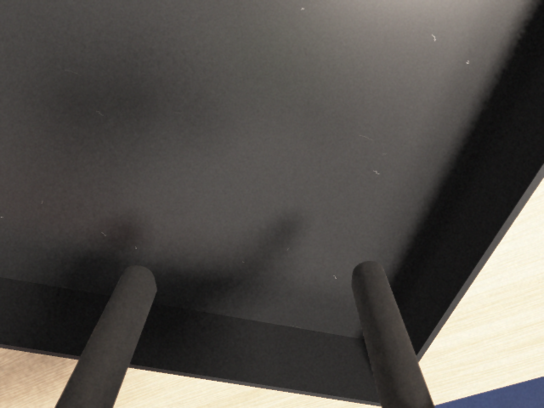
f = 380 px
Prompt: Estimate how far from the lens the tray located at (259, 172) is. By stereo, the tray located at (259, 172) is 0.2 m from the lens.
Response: 0.2 m.

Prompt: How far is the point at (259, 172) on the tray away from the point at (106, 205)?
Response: 0.09 m.

